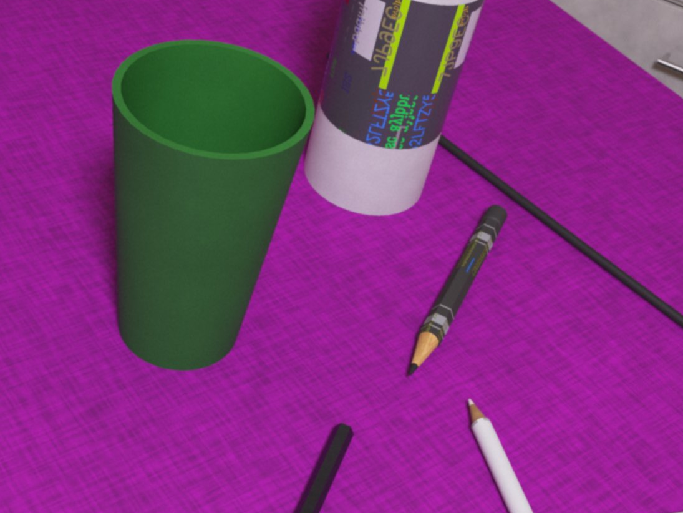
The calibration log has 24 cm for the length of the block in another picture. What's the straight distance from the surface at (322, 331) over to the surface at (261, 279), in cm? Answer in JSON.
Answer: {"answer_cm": 3.8}
